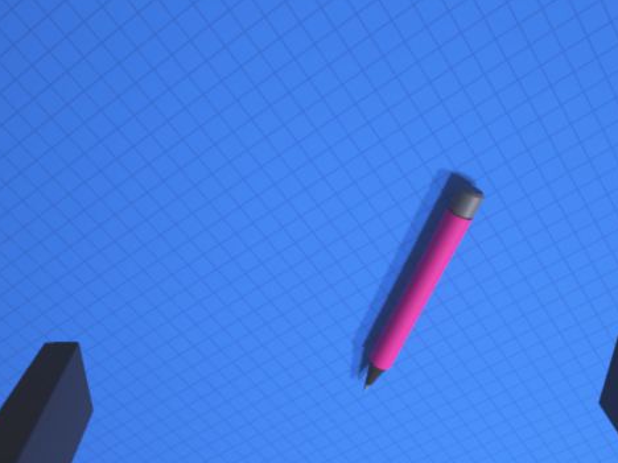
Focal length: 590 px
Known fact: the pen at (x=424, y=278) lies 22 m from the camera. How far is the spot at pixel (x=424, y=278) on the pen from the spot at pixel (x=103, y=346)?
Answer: I'd say 14 cm.
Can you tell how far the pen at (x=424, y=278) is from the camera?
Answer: I think there's been a mix-up: it looks like 22 cm, not 22 m.
